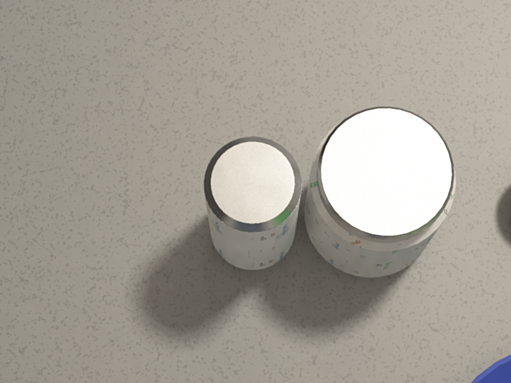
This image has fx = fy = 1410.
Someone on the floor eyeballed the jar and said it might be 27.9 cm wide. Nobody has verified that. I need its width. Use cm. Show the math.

Depth: about 79.1 cm
Edge pixels: (316, 150), (436, 230)
Size in the image = sqrt((436 - 316)^2 + (230 - 150)^2) = 144 px
Real size = depth * size in the image / focal length = 79.1 * 144 / 1410 = 8.1 cm
